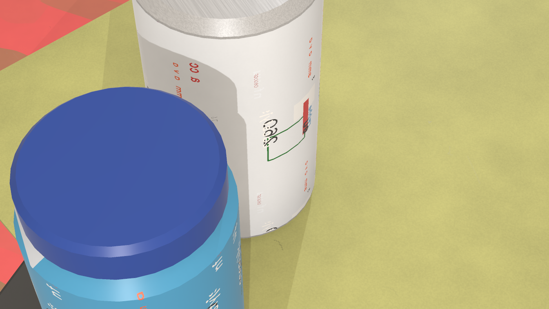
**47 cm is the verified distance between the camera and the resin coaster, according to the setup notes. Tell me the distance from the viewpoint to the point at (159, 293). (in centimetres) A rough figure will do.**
27 cm.

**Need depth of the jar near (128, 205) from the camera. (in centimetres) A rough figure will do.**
27 cm.

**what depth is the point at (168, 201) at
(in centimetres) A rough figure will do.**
27 cm.

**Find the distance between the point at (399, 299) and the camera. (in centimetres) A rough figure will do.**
39 cm.

